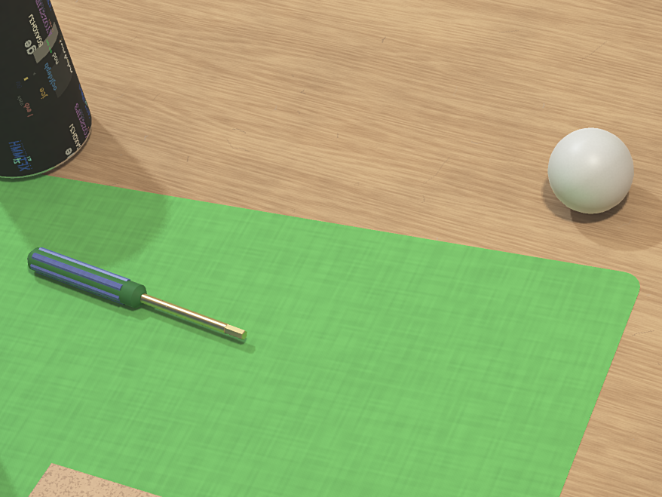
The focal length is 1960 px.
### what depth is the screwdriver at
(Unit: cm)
Roughly 92.1 centimetres

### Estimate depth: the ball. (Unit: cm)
Roughly 89 centimetres

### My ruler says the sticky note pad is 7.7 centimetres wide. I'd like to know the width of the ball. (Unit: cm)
Roughly 3.9 centimetres

